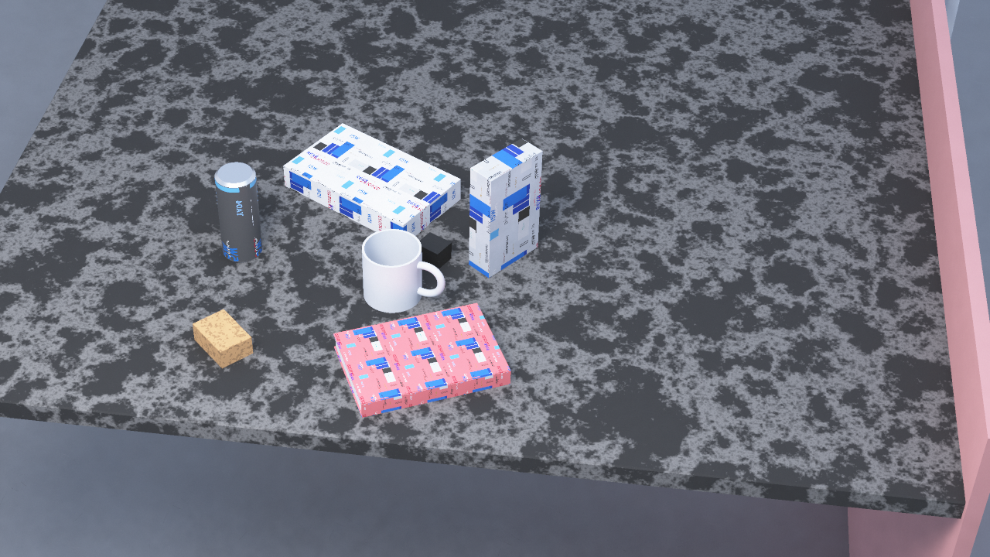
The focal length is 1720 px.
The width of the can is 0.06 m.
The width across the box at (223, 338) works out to 0.08 m.
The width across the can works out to 0.06 m.
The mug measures 0.11 m across.
